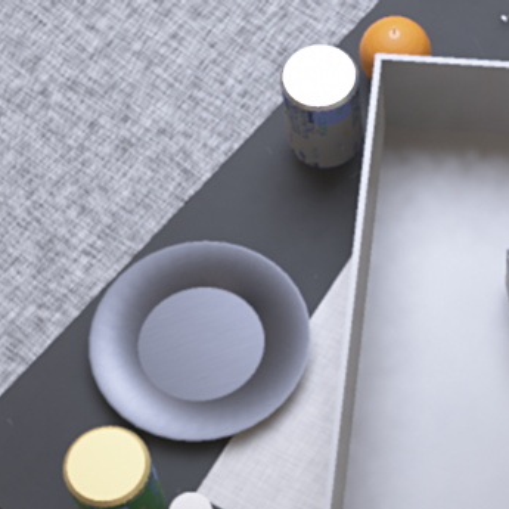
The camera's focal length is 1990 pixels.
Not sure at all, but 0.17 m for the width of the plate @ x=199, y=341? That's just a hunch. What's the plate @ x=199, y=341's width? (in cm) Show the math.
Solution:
Distance from the camera ≈ 185.3 cm
Opposite edges: (89, 341), (309, 341)
Size in the image = 309 − 89 = 220 px
Actual size = distance from the camera × size in the image / focal length = 185.3 × 220 / 1990 = 20.5 cm
